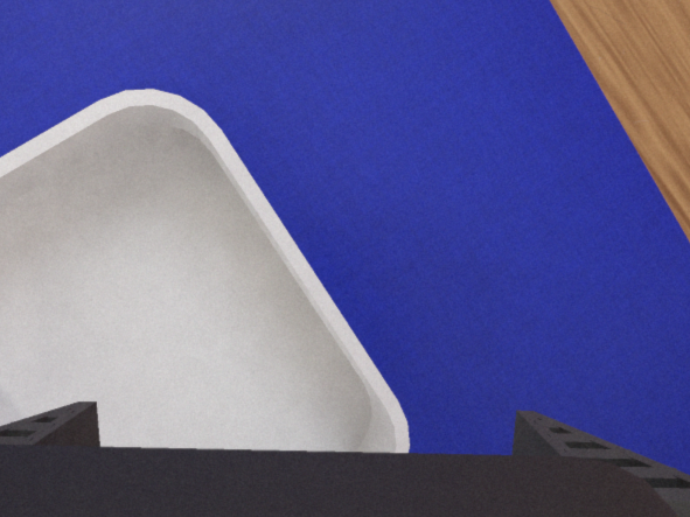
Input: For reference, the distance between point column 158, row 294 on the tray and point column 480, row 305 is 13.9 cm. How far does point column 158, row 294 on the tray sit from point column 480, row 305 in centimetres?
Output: 13.9
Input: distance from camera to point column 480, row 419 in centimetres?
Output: 26.1
